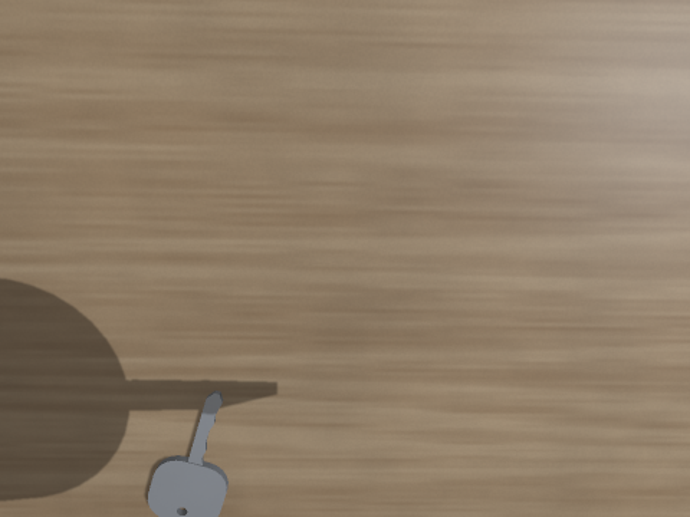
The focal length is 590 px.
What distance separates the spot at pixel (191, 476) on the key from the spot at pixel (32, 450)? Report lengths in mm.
60 millimetres.
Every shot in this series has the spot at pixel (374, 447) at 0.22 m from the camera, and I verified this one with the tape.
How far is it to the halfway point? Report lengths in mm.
110 millimetres.
